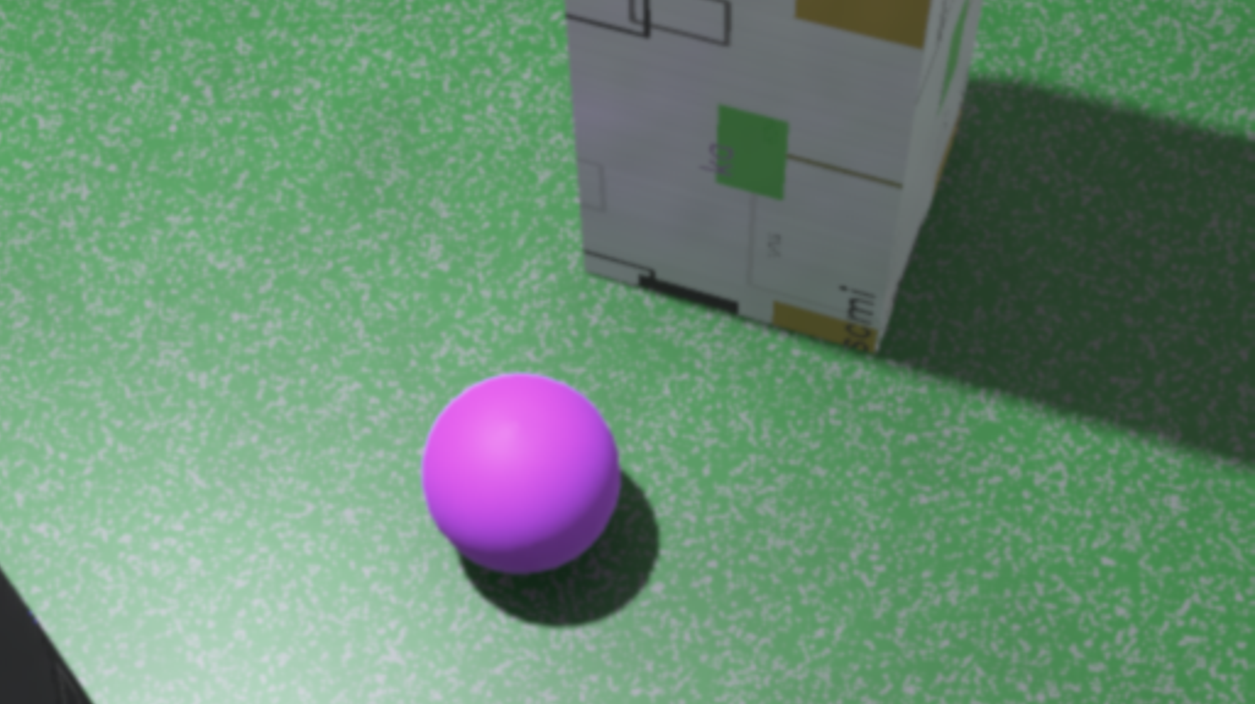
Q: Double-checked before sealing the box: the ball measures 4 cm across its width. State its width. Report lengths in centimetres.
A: 4 cm wide.
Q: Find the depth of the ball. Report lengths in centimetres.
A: Depth: 42 cm.
